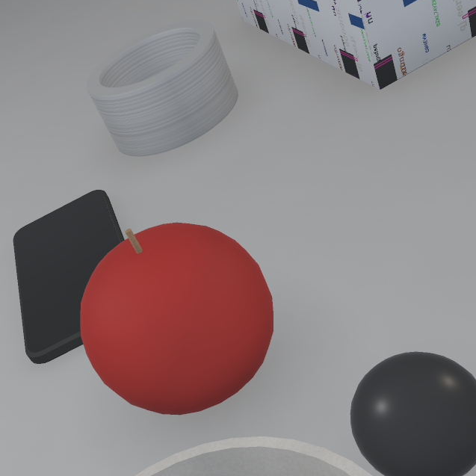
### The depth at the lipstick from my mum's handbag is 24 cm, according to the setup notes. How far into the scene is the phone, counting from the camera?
Around 41.9 cm

